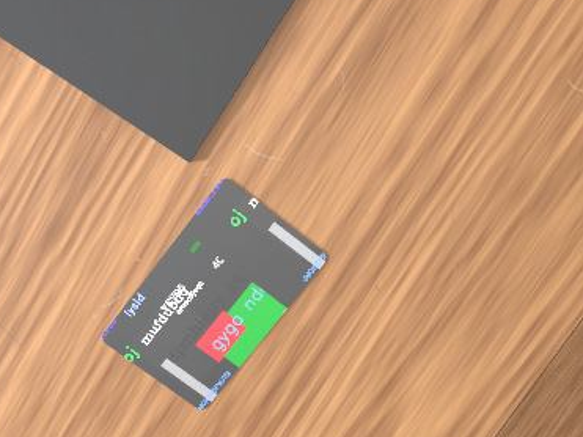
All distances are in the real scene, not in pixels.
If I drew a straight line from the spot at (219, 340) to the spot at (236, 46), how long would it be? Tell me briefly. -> 11.8 centimeters or so.
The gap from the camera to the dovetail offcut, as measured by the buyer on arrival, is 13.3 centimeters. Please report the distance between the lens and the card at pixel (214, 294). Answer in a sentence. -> The camera is 25.7 centimeters from the card at pixel (214, 294).
